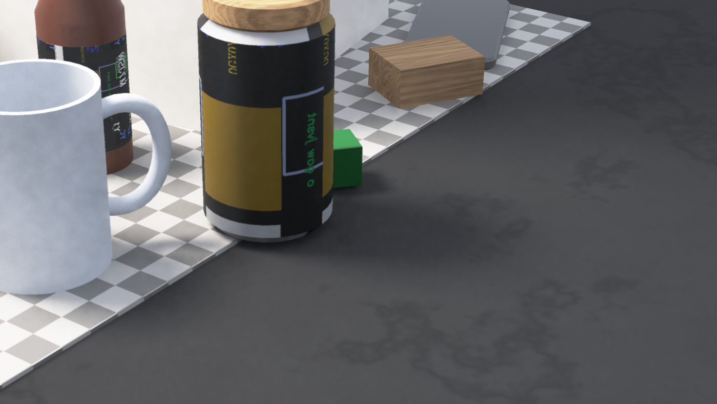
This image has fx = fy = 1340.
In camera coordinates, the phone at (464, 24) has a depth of 103 cm.
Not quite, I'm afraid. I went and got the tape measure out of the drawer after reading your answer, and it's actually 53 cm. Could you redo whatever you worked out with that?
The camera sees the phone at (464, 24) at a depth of 53 cm.
